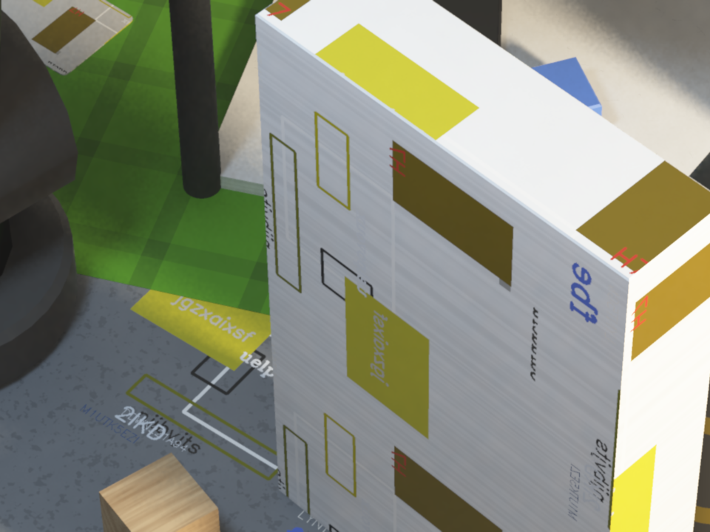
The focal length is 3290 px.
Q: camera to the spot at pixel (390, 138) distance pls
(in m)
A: about 1.25 m
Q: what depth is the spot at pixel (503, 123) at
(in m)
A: about 1.23 m
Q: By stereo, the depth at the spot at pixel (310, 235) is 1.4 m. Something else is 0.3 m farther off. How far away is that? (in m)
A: 1.7 m
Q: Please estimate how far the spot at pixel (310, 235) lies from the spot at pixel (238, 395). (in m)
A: about 0.22 m
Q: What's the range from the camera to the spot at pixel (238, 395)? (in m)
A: about 1.61 m
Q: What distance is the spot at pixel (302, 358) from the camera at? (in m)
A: about 1.47 m
